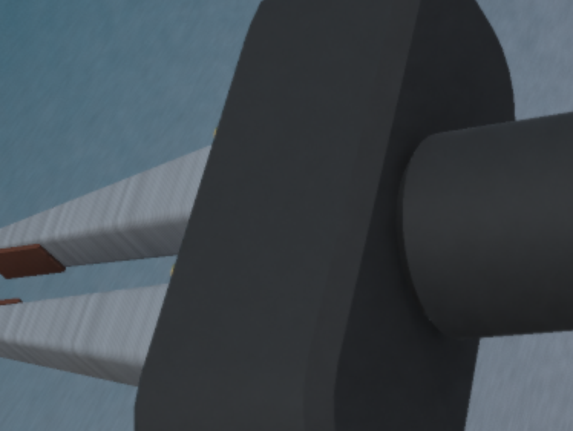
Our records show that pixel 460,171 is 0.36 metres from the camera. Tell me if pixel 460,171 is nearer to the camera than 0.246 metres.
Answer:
Nope
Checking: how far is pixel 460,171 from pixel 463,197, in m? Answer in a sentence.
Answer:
A straight line from pixel 460,171 to pixel 463,197 would be 0.008 metres long.
